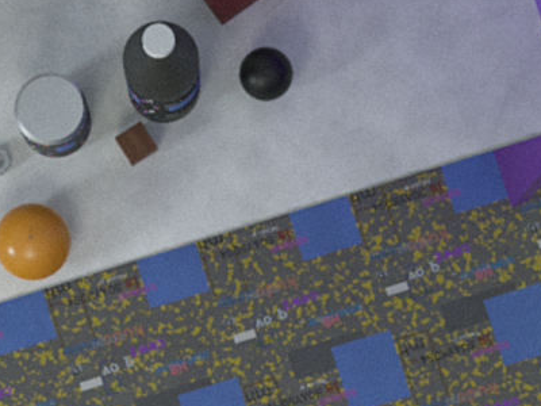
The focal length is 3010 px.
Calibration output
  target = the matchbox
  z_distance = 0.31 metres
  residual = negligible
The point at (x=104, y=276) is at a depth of 3.85 metres.
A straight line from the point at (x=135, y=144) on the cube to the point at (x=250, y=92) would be 0.13 metres long.
